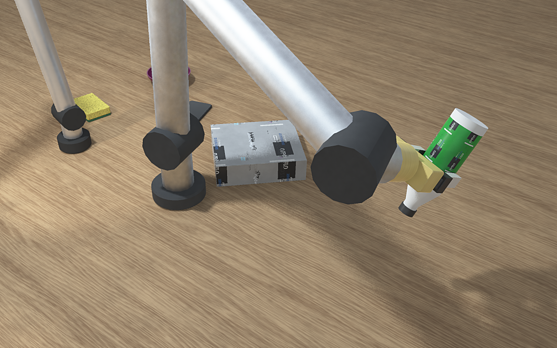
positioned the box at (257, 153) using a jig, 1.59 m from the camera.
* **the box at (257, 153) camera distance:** 1.59 m.
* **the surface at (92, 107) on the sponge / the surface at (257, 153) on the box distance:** 0.63 m.
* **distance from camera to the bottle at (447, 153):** 1.12 m.
